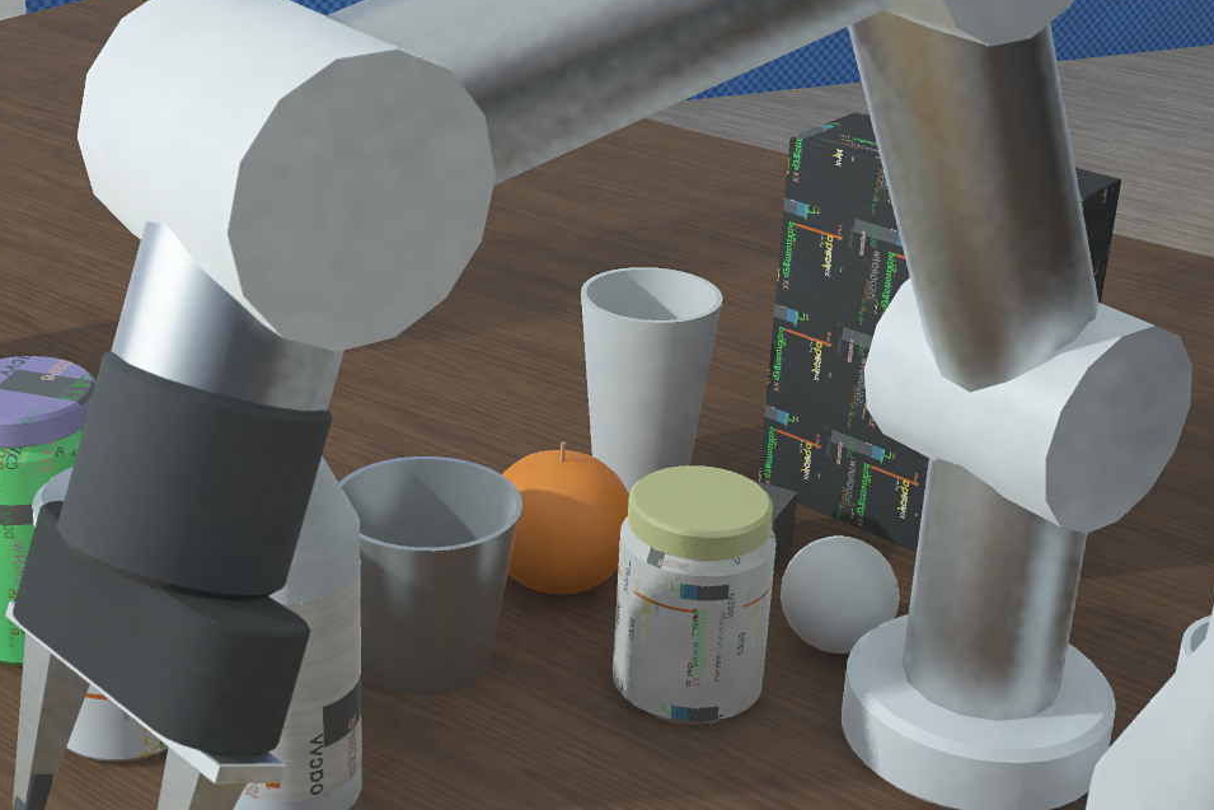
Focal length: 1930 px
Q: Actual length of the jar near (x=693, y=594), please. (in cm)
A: Approx. 11.7 cm.
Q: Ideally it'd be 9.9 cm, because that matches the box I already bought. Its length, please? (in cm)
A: Approx. 11.7 cm.
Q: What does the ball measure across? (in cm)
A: Approx. 5.5 cm.
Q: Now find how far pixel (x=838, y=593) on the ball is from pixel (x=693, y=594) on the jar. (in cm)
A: Approx. 9.7 cm.
